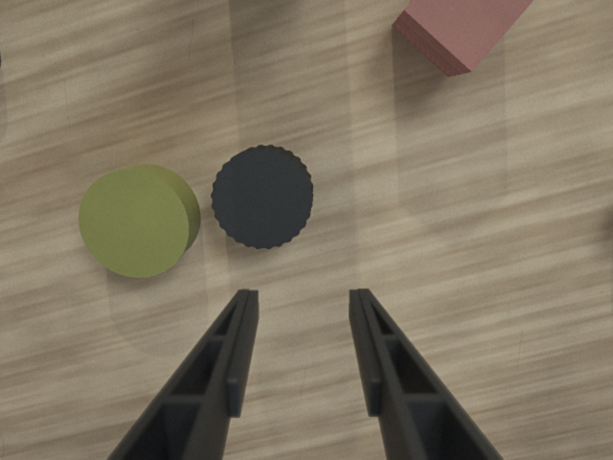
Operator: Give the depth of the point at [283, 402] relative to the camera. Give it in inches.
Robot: 10.4 in
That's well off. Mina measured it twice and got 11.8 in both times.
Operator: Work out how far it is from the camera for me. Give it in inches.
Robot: 11.8 in
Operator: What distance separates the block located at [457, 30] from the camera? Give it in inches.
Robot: 8 in
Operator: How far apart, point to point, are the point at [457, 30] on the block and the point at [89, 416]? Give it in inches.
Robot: 12.2 in
